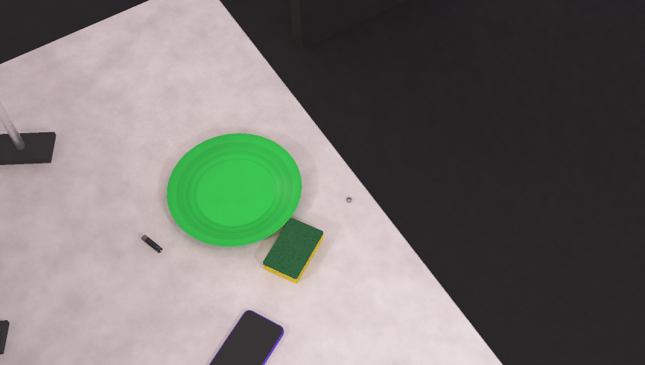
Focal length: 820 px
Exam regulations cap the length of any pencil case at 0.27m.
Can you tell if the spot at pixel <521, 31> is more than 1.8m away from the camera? yes
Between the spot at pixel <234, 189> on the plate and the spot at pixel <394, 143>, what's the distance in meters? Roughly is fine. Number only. 1.1
